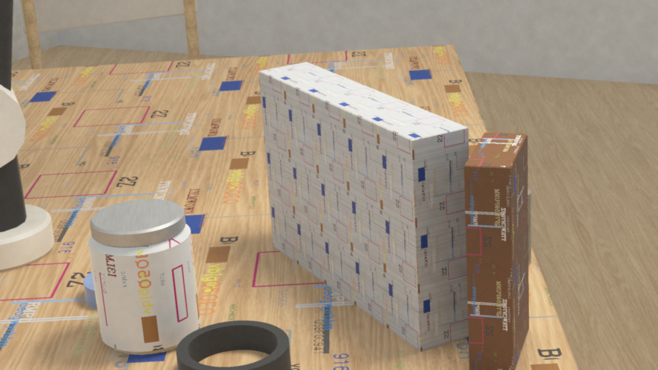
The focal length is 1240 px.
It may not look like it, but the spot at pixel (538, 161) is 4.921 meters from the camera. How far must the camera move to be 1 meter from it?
3.921 meters.
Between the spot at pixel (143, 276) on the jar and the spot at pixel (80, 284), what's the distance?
0.264 meters.
